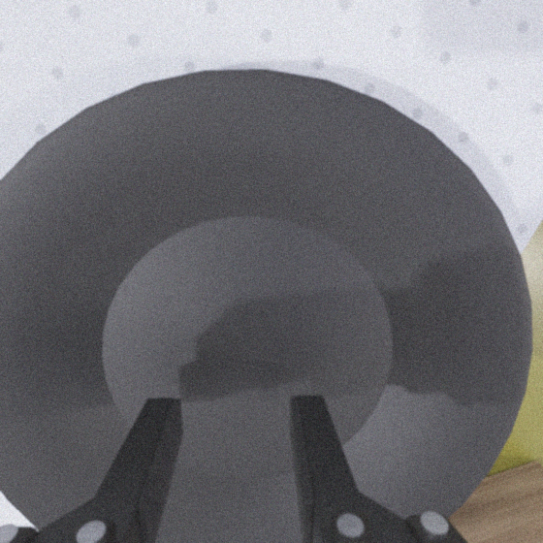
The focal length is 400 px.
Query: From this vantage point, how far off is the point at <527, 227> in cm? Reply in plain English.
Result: Roughly 12.2 cm.
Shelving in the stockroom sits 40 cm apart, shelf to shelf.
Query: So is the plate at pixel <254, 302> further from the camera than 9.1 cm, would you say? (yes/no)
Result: Yes
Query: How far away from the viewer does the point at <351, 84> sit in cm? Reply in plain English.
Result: The camera is 10.9 cm from the point at <351, 84>.
